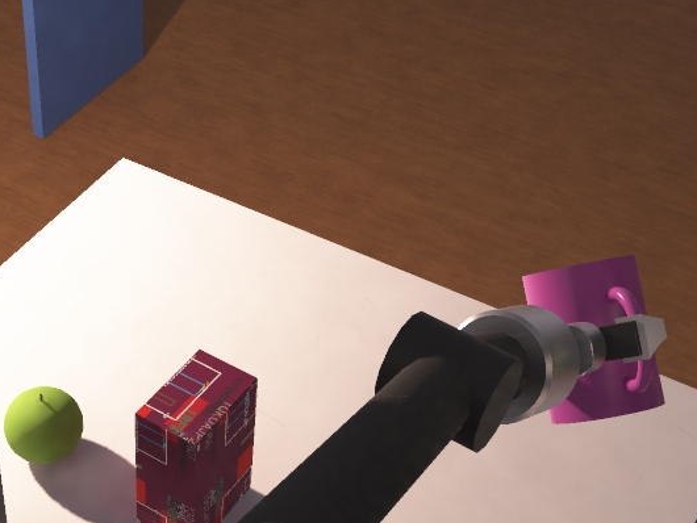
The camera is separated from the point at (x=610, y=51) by 3719 mm.
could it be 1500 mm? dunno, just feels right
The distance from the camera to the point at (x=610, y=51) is 3719 mm.
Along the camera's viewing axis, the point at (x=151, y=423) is 1131 mm out.
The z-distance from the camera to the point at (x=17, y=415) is 1244 mm.
